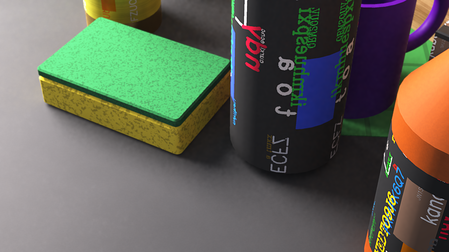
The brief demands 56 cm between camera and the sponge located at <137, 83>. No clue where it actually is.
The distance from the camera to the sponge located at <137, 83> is 42 cm.
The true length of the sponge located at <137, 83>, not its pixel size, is 10 cm.
